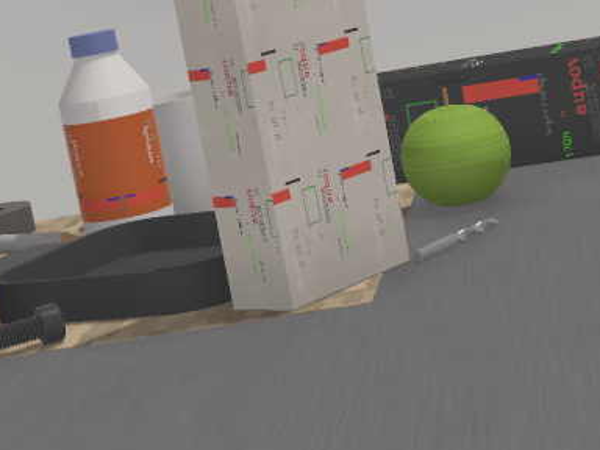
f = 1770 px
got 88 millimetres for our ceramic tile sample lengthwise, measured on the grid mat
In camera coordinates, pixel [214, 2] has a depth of 802 millimetres.
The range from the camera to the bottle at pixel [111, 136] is 1093 millimetres.
